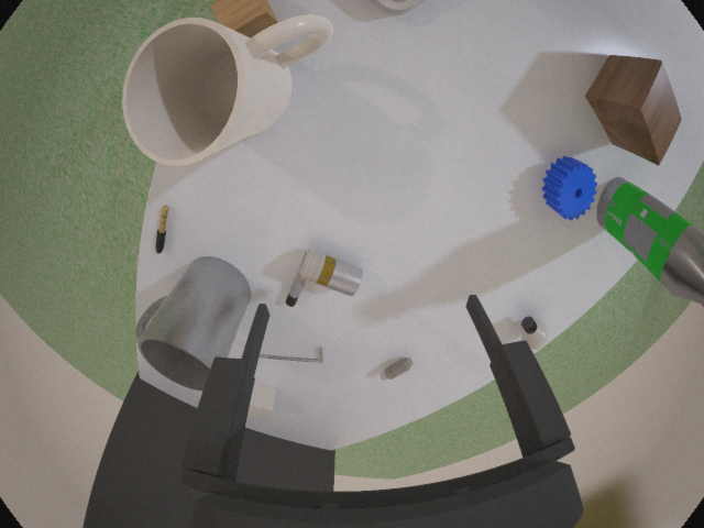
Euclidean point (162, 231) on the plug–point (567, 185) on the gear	14.1 in
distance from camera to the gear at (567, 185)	6.1 in
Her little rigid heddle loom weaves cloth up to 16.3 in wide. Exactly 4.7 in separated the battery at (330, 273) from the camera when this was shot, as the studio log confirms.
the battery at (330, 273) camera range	4.7 in
